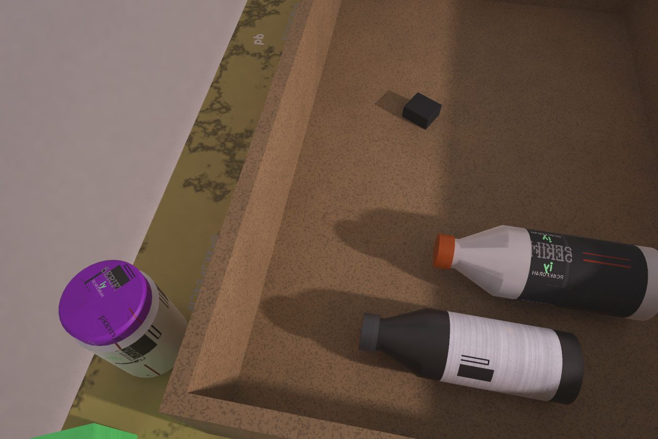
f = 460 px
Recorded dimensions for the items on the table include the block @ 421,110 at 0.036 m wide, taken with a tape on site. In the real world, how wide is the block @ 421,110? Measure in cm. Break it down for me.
True size: about 3.6 cm (your figure)
No estimate is needed, so the answer is 3.6 cm.
